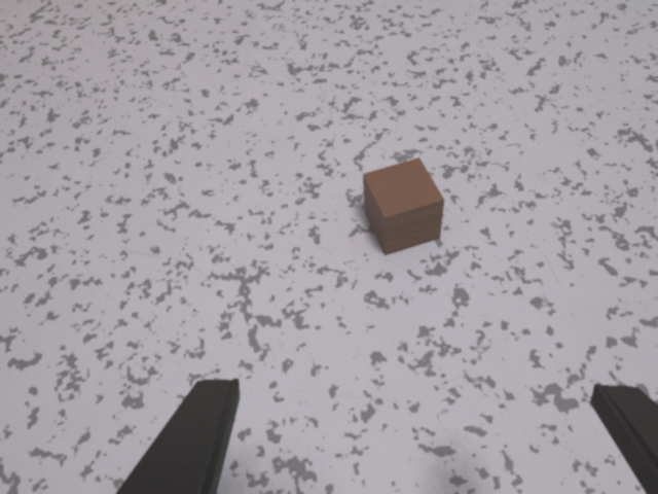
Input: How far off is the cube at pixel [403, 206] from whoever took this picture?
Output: Close to 23.7 cm.
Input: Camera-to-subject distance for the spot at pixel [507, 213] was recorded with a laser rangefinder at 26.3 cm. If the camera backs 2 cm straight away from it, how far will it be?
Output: That comes to 28.3 cm.
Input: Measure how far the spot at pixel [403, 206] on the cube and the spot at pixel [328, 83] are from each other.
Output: 12 cm
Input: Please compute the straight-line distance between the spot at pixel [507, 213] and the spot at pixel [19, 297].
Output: 21.6 cm
